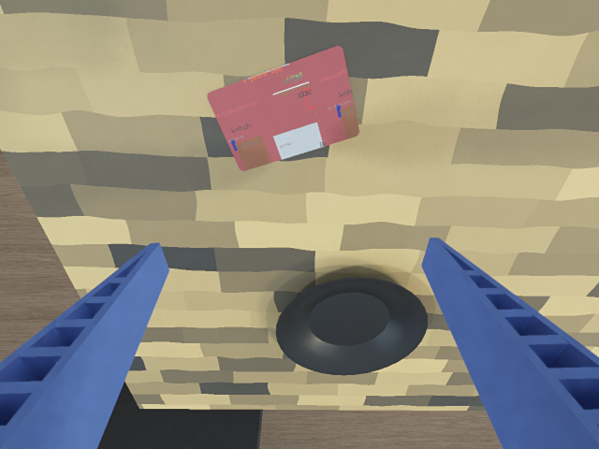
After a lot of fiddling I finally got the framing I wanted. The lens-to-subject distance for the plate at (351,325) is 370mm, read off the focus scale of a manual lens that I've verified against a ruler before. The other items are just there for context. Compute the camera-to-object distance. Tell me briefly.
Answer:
The camera is 370mm from the plate at (351,325).
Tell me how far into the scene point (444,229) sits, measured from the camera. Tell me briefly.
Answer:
It's 297mm away.
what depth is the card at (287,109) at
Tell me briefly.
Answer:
232mm from the camera.
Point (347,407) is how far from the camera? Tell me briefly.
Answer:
The camera is 492mm from point (347,407).
